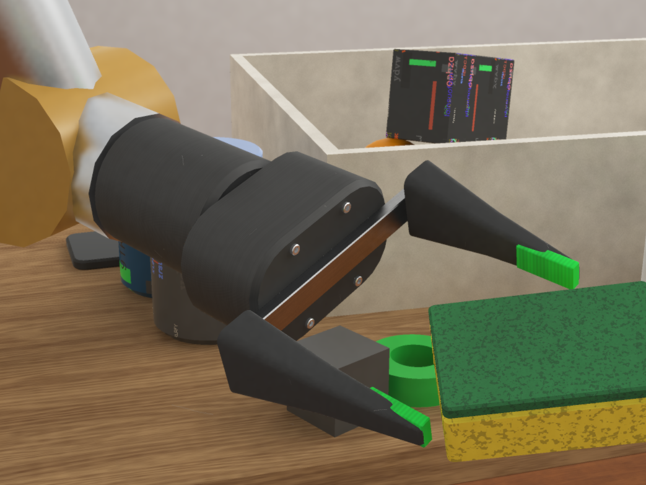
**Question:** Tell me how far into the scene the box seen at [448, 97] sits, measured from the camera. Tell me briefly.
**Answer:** 0.905 meters from the camera.

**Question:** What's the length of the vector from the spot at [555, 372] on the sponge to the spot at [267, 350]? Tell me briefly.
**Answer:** About 0.111 meters apart.

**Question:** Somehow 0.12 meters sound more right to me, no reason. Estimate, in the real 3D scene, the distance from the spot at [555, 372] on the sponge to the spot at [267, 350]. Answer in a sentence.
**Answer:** They're about 0.111 meters apart.

